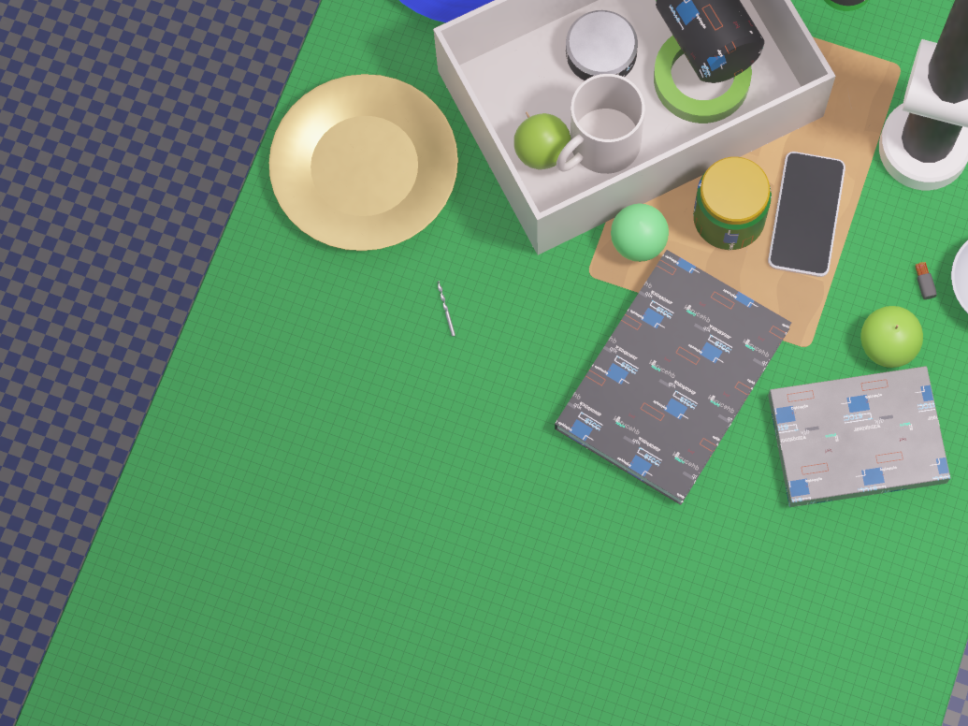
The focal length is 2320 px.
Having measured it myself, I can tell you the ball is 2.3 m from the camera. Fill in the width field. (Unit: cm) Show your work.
Depth ~ 230.0 cm (your figure)
Opposite edges: (611, 232), (668, 232)
Apparent span = 668 - 611 = 57 px
Real span = depth * apparent span / focal length = 230.0 * 57 / 2320 = 5.7 cm
